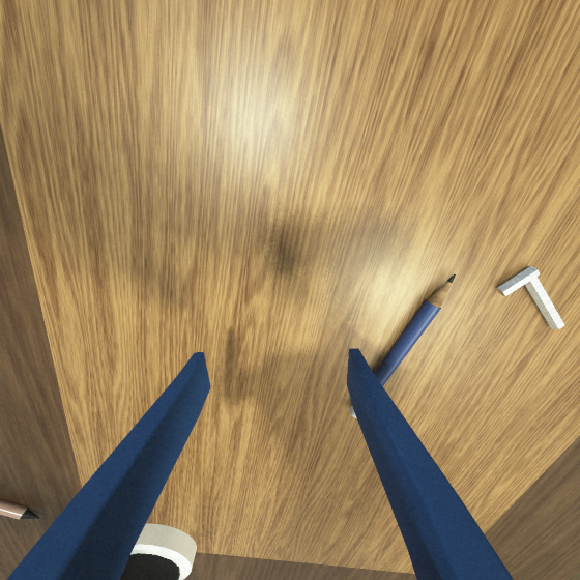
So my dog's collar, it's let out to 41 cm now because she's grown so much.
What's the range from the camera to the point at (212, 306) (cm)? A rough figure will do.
17 cm

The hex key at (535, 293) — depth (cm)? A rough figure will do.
16 cm

